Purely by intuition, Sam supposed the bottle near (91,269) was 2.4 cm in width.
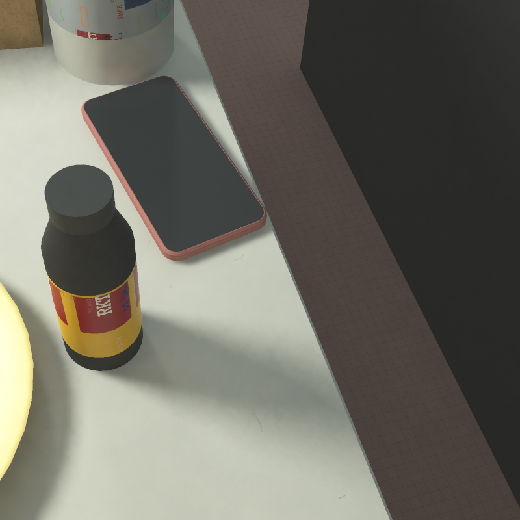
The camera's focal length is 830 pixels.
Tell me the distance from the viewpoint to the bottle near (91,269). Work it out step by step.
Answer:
True size ~ 4.3 cm
Edges: (47, 277), (136, 257)
Apparent size = sqrt((136 - 47)**2 + (277 - 257)**2) = 91 px
Distance = focal length * true size / apparent size = 830 * 4.3 / 91 = 39.2 cm
